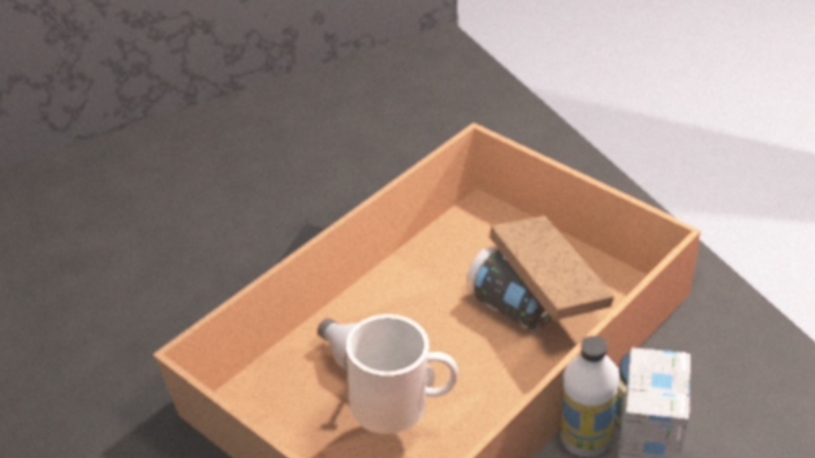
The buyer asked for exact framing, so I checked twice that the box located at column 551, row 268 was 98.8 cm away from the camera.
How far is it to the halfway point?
49.4 cm
